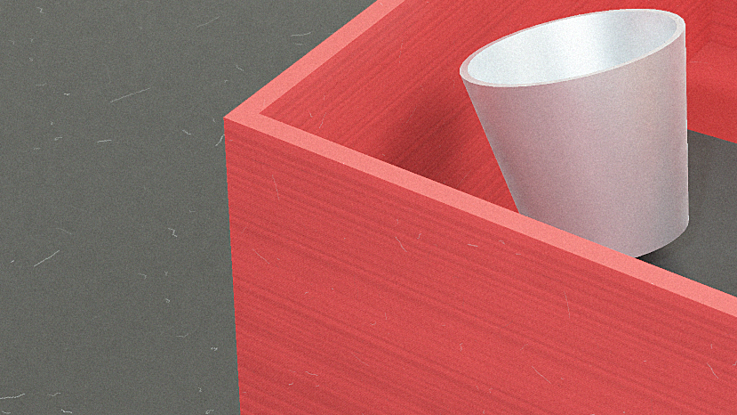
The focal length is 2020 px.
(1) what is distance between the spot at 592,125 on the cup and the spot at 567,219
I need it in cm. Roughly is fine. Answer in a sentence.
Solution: I'd say 4 centimeters.
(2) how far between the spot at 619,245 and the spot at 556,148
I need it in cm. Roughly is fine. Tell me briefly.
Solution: roughly 5 centimeters
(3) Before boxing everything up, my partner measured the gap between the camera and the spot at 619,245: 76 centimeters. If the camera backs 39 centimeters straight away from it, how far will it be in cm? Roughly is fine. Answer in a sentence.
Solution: It works out to 115 centimeters.
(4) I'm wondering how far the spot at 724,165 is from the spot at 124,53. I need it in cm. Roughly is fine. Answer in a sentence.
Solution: I get 36 centimeters.
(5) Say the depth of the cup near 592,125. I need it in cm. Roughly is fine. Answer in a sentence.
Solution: The depth is 74 centimeters.
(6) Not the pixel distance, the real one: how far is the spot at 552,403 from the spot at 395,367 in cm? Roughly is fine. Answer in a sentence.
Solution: It comes to 7 centimeters.
